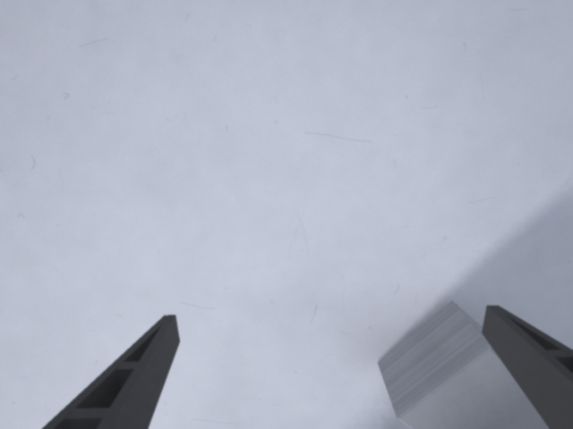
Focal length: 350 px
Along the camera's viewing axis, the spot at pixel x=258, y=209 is 6.6 inches out.
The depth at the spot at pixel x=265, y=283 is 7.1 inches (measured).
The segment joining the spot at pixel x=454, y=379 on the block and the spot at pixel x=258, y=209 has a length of 4.6 inches.
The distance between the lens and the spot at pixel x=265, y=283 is 7.1 inches.
